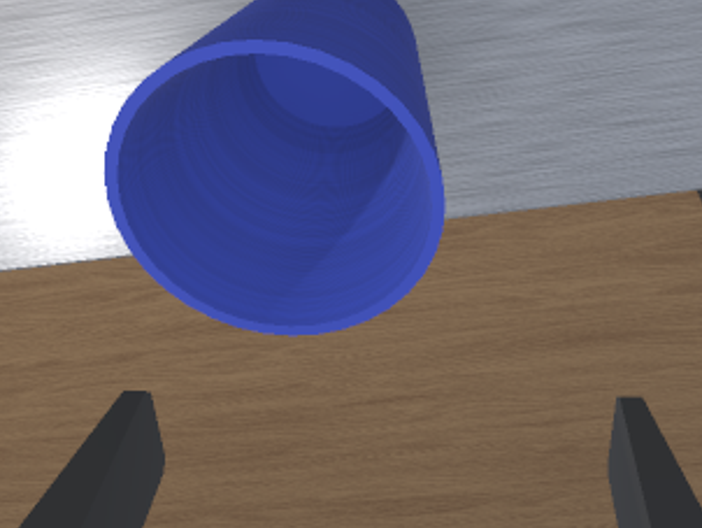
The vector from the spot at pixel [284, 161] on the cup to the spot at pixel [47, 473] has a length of 1326 millimetres.
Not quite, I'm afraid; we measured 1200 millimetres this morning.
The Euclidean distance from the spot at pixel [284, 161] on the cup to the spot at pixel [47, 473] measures 1200 millimetres.
